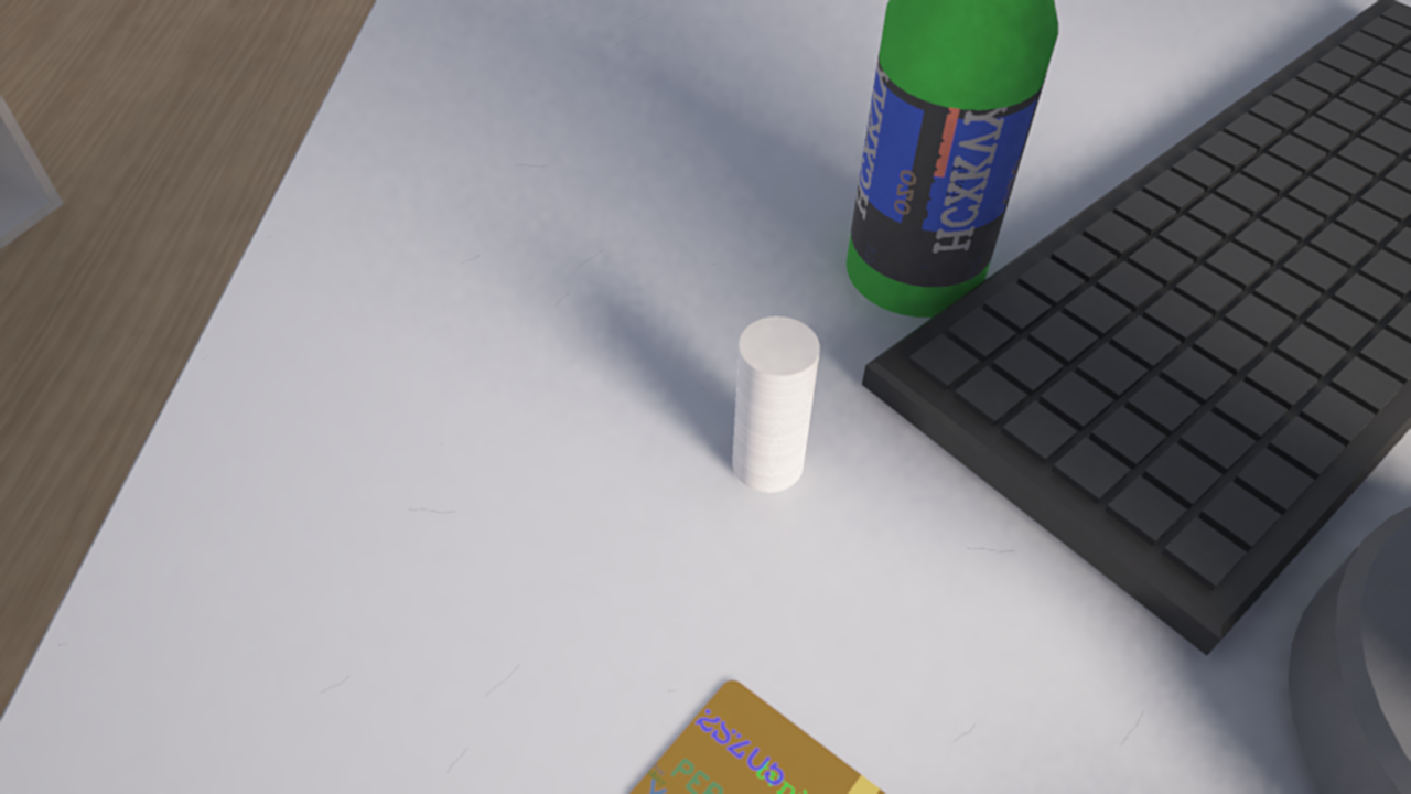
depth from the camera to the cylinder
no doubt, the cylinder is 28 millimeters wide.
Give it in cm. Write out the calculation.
Actual span = 2.8 cm (your figure)
Edge pixels: (736, 399), (811, 409)
Span in pixels = √((811 − 736)² + (409 − 399)²) = 76 px
Focal length ≈ 1060 px
Depth = focal length × actual span / span in pixels = 1060 × 2.8 / 76 = 39.1 cm
